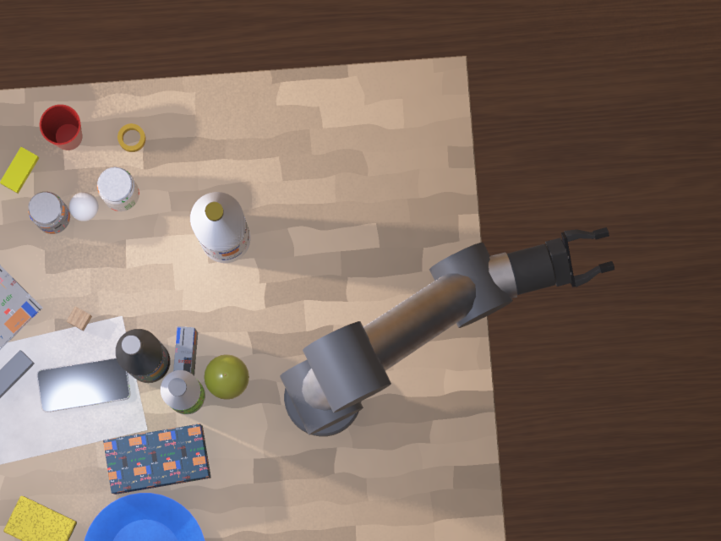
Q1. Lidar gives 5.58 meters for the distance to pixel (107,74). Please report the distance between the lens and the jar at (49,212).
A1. about 4.51 meters

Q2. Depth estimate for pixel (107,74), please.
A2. 5.58 meters

